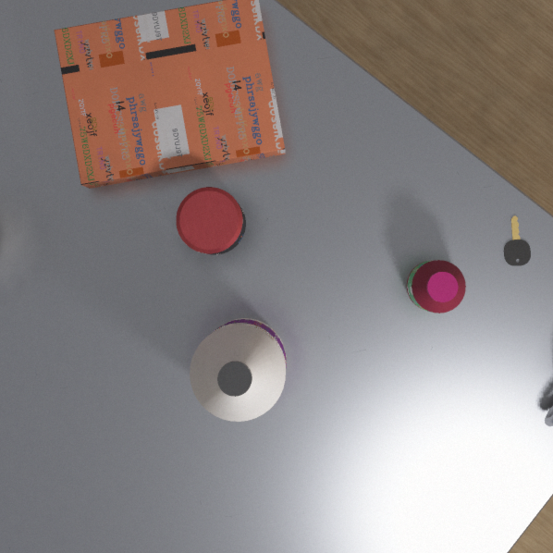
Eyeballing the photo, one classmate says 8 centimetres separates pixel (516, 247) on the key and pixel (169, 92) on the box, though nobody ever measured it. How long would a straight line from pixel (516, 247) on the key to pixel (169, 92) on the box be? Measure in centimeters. about 40 centimetres
